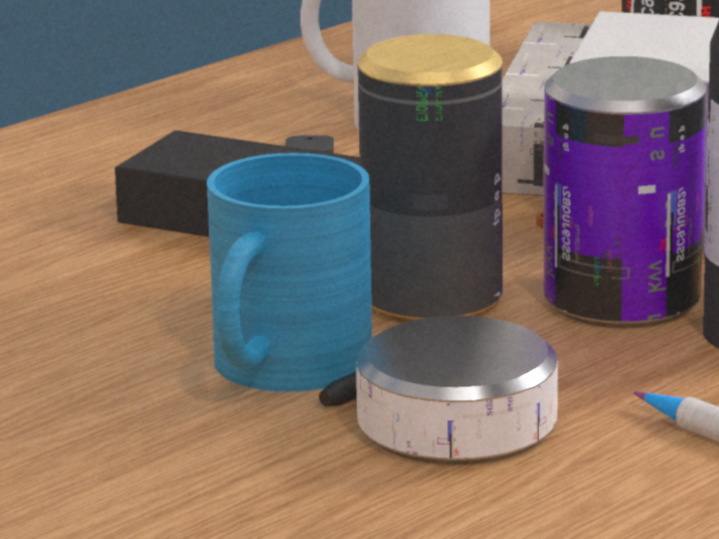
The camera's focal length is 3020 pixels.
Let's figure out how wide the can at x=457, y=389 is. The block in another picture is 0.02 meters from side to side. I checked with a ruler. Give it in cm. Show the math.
Distance from the camera ≈ 126.4 cm
Endpoints: (357, 390), (556, 390)
Apparent span = 556 - 357 = 199 px
Real span = distance from the camera × apparent span / focal length = 126.4 × 199 / 3020 = 8.3 cm
